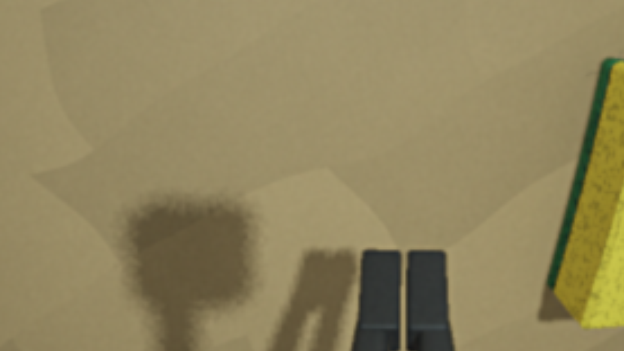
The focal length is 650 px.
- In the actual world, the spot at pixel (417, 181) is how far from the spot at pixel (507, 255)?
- approx 1.8 in
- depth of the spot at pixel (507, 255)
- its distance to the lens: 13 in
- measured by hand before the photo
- Based on your figure, 13 in.
